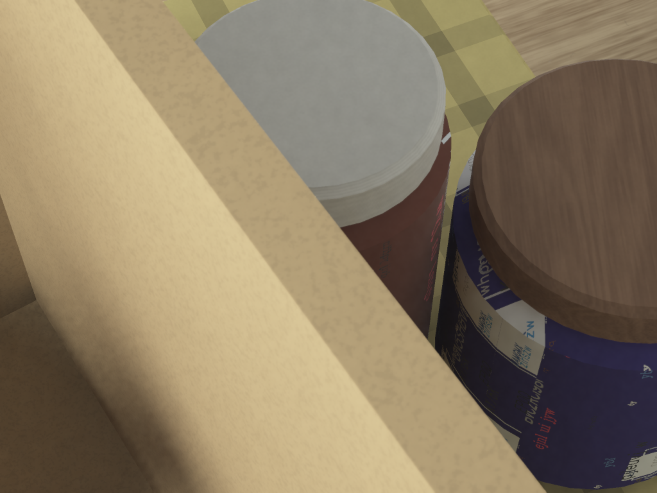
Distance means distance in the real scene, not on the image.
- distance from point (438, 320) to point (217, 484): 13 cm.
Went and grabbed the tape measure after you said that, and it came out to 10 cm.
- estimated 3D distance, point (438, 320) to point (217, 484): 10 cm.
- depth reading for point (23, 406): 30 cm.
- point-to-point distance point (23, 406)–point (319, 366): 19 cm.
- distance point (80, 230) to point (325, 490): 8 cm.
